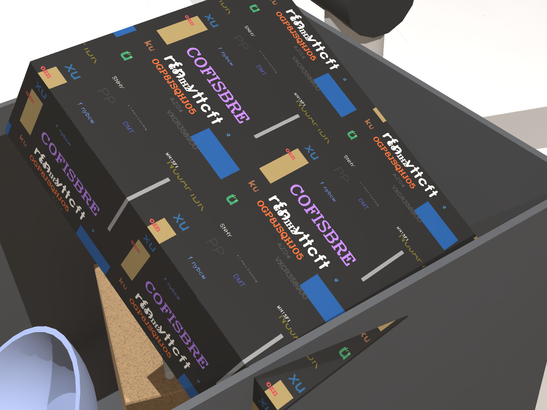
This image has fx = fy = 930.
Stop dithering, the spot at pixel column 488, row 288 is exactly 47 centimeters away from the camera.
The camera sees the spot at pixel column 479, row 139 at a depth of 53 centimeters.
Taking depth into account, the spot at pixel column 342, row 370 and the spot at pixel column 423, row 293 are 5 centimeters apart.
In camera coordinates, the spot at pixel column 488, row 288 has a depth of 47 centimeters.
